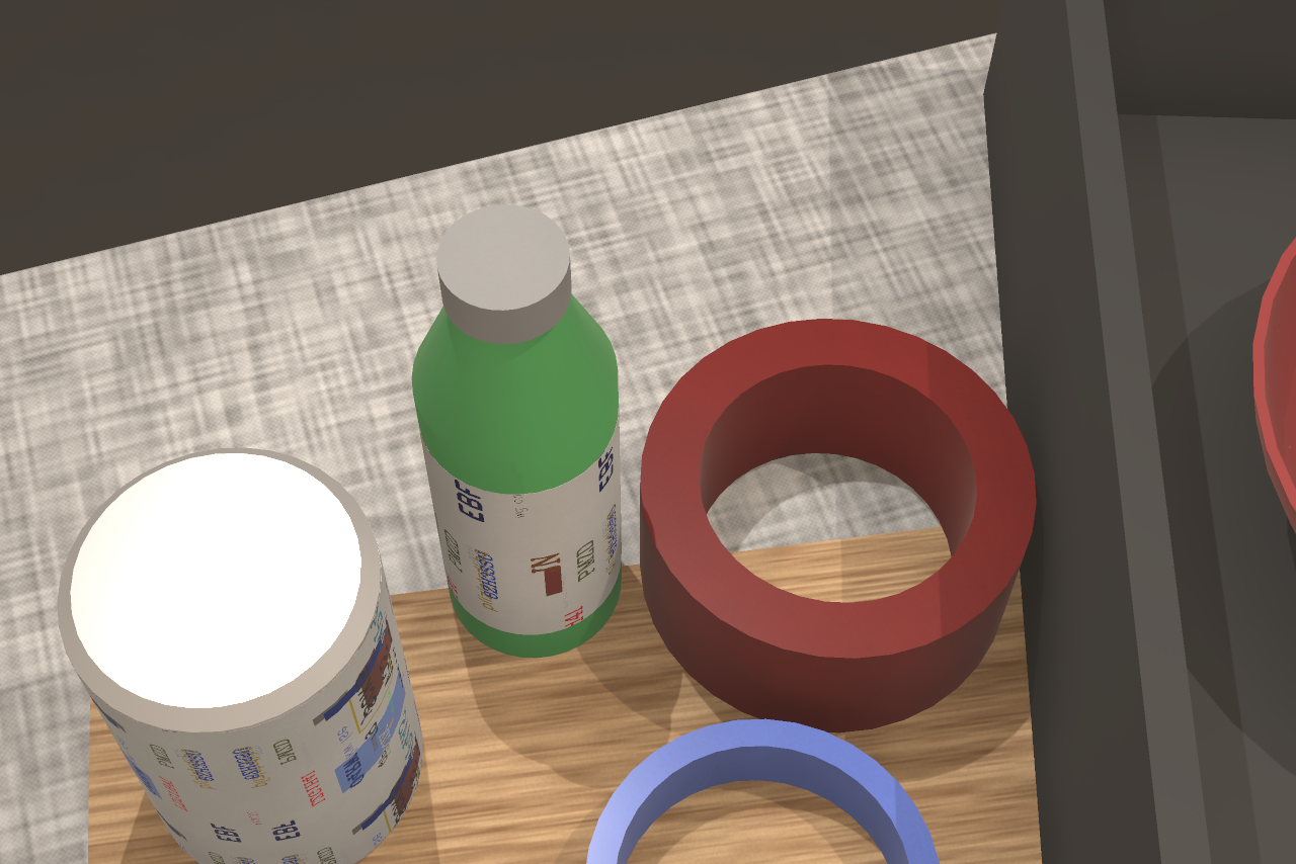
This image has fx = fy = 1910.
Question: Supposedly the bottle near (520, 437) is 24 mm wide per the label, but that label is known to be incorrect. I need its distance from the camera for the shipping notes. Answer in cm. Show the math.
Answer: Actual span ≈ 4.9 cm
Opposite edges: (420, 433), (619, 428)
Span in pixels = √((619 - 420)² + (433 - 428)²) = 199 px
Depth = focal length · actual span / span in pixels = 1910 · 4.9 / 199 = 47.0 cm
